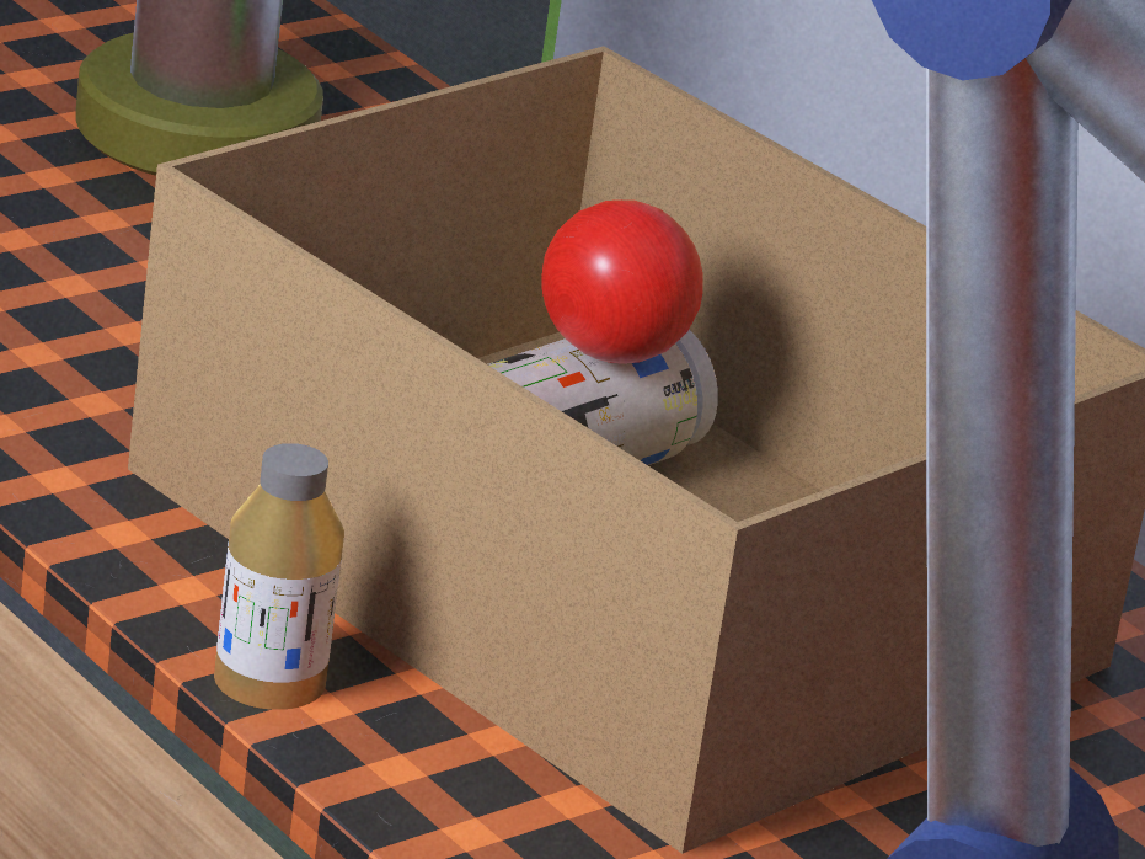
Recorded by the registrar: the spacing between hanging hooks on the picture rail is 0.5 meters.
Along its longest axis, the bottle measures 0.13 meters.
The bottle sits 2.1 meters from the camera.
